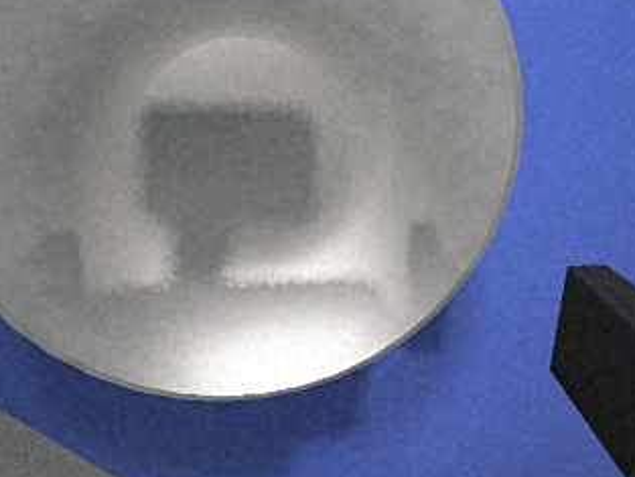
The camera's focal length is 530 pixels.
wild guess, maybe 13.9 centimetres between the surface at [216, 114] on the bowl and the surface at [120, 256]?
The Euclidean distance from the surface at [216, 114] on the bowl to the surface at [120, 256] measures 6.7 centimetres.
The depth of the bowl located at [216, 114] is 19.5 centimetres.
